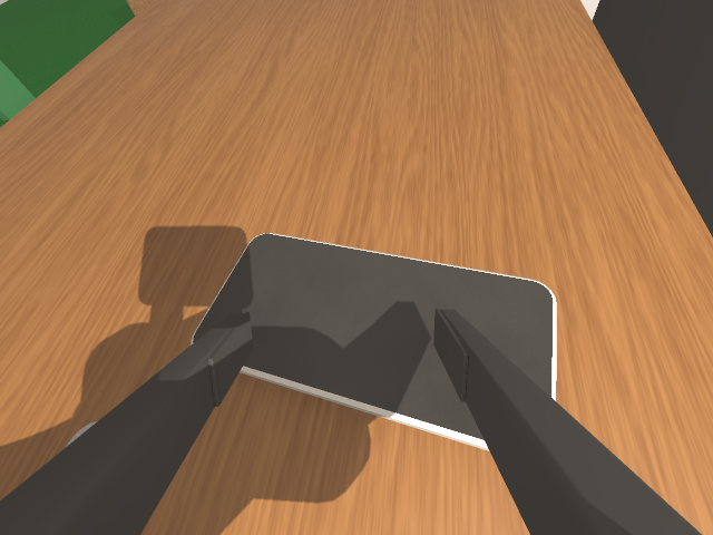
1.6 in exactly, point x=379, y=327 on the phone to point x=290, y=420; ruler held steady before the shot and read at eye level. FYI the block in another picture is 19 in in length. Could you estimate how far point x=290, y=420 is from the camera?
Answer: 4.2 in
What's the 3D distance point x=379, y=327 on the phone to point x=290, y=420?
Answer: 1.6 in
